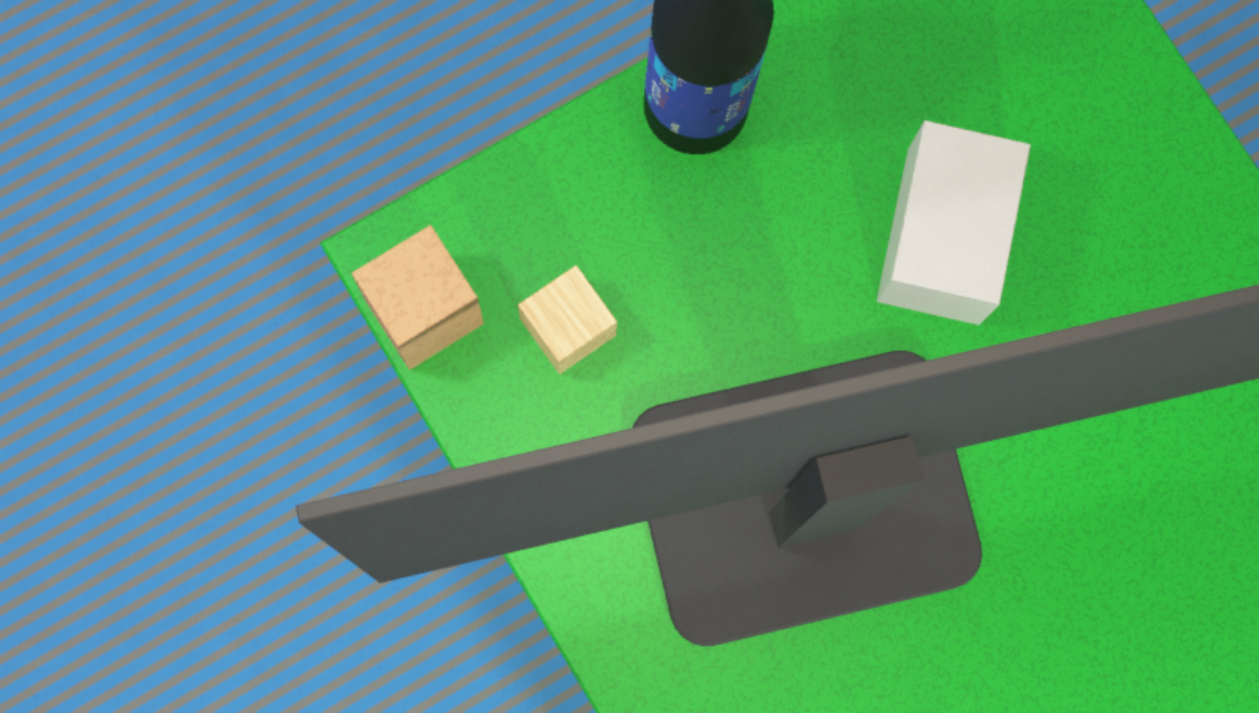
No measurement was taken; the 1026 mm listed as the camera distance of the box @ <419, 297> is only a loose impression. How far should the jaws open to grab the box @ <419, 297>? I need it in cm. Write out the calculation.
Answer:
Distance from the camera ~ 128.2 cm
Edge pixels: (378, 322), (459, 272)
Size in the image = sqrt((459 - 378)**2 + (322 - 272)**2) = 95 px
Focal length ~ 1950 px
Physical size = distance from the camera * size in the image / focal length = 128.2 * 95 / 1950 = 6.2 cm
